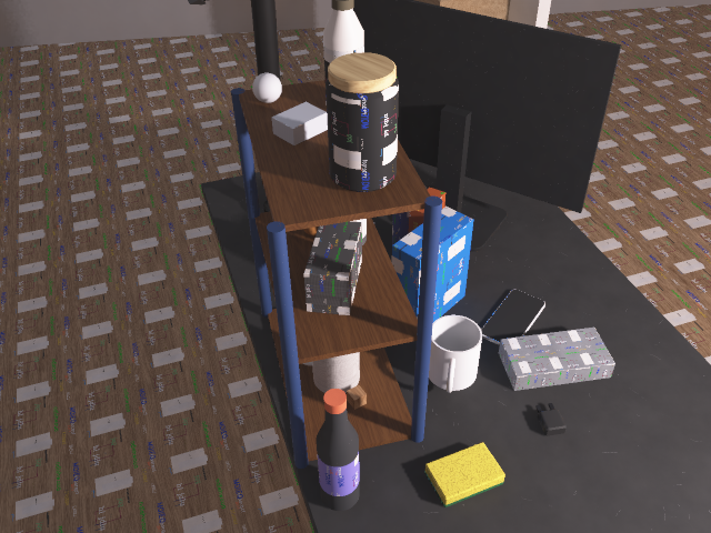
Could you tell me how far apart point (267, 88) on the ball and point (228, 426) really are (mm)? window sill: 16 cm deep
Roughly 1355 mm
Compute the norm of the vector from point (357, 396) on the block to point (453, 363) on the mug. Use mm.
Roughly 170 mm
